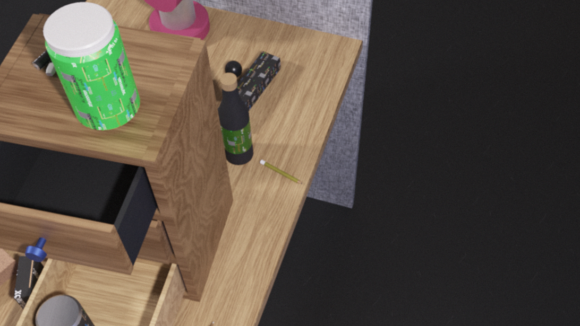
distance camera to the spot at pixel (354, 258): 215 centimetres
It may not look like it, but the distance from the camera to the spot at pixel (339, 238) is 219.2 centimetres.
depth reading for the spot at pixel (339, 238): 219.2 centimetres
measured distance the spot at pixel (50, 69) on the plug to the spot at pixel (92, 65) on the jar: 19.1 centimetres
